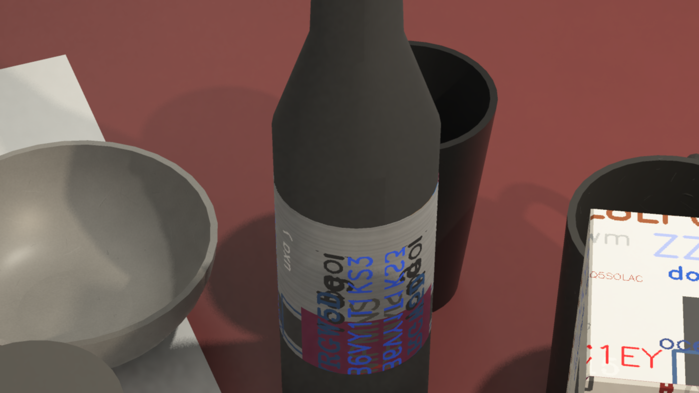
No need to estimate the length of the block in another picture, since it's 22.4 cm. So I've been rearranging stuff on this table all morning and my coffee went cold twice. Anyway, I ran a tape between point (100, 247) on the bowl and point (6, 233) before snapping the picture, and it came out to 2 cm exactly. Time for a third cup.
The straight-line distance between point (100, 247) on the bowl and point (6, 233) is 2 cm.
